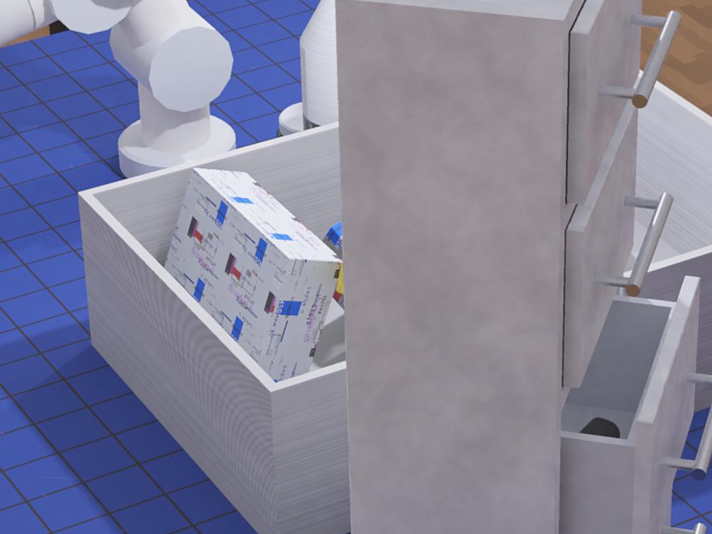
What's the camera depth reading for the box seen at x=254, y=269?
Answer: Its depth is about 2.35 metres.
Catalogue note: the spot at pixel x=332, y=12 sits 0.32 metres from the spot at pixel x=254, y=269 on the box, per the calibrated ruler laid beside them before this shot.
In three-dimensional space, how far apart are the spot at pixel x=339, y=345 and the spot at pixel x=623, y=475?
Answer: I get 0.67 metres.
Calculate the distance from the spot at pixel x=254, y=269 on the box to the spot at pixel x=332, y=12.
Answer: 0.32 metres
